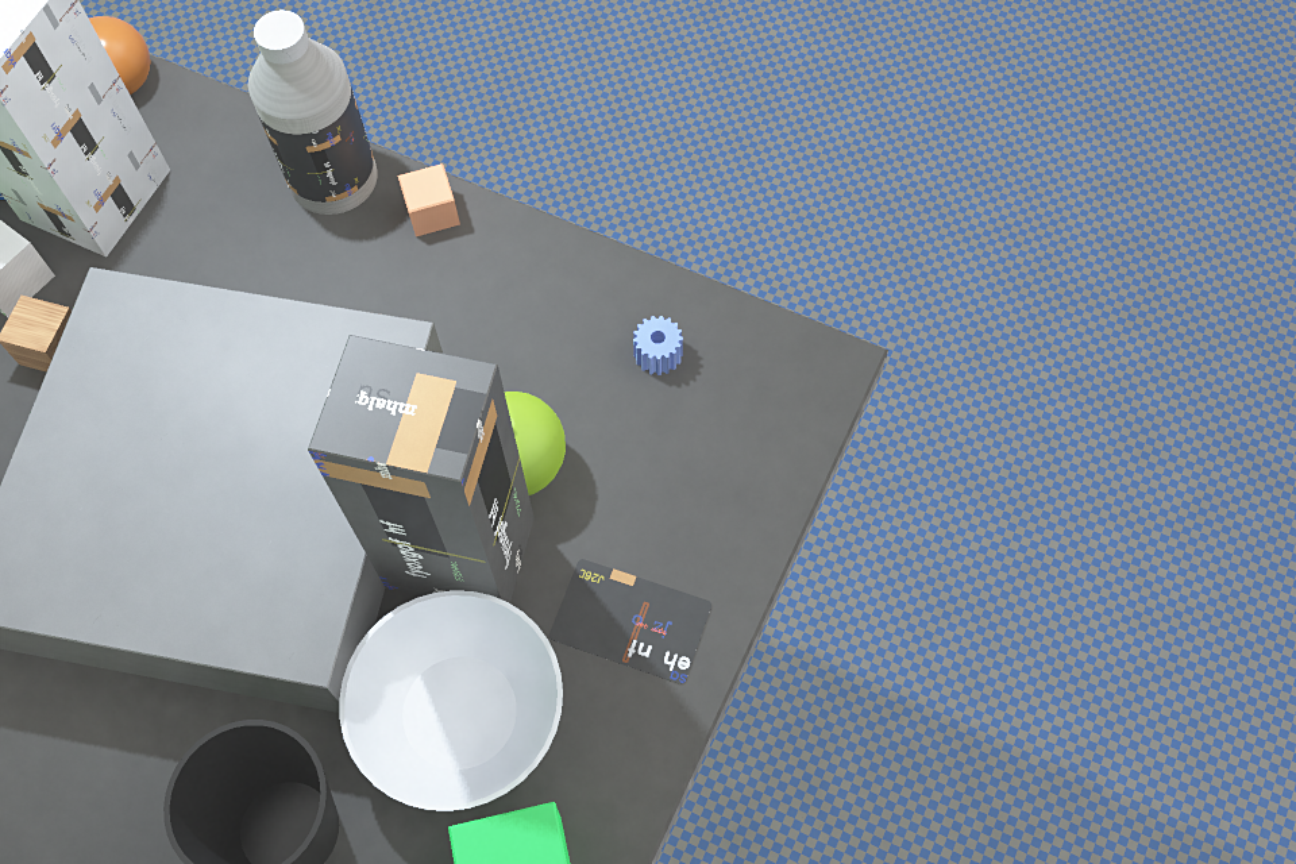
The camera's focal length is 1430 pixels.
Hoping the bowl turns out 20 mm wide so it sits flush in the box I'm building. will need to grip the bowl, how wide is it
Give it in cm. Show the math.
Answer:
Distance from the camera ≈ 80.1 cm
Endpoints: (370, 780), (530, 620)
Size in the image = √((530 - 370)² + (780 - 620)²) = 226 px
Physical size = distance from the camera × size in the image / focal length = 80.1 × 226 / 1430 = 12.7 cm
